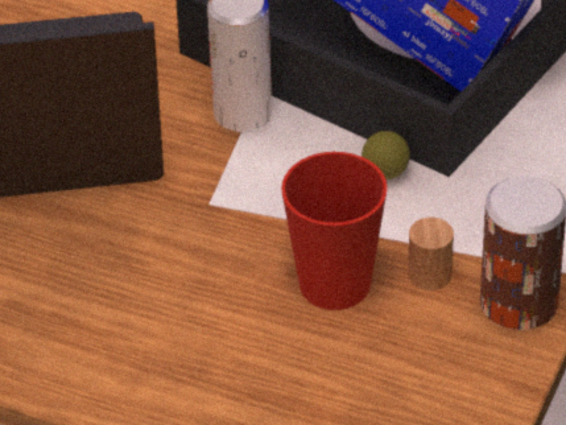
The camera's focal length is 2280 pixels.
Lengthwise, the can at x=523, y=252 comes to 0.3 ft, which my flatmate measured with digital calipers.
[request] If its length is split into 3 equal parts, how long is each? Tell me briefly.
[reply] It works out to 0.1 ft.
